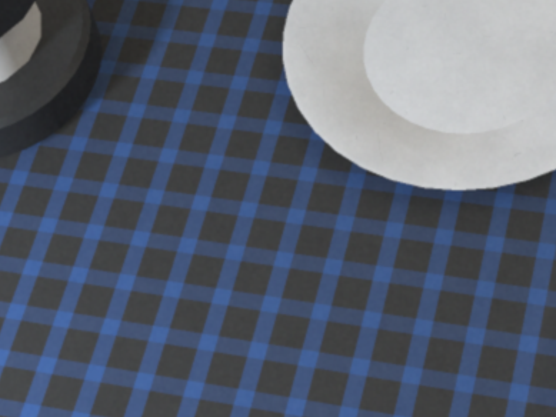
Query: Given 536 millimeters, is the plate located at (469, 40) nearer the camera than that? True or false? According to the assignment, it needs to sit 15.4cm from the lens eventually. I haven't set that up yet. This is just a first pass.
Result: false
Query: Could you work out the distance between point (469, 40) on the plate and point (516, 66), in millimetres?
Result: about 35 millimeters
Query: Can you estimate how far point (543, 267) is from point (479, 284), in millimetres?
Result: about 37 millimeters
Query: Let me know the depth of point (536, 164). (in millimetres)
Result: about 863 millimeters
